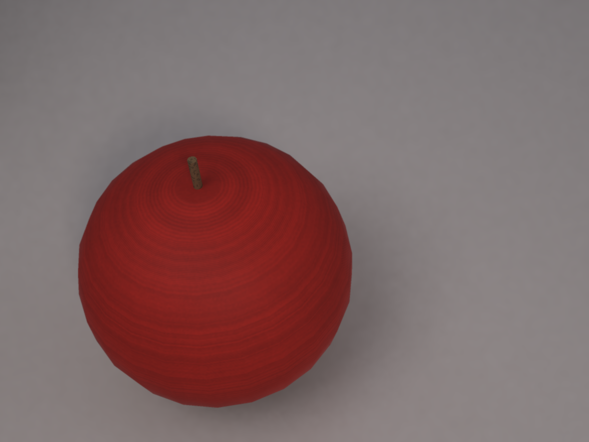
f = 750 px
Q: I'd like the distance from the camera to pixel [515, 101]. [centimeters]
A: About 32.8 centimeters
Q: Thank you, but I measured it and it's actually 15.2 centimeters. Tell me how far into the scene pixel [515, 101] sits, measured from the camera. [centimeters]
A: 15.2 centimeters
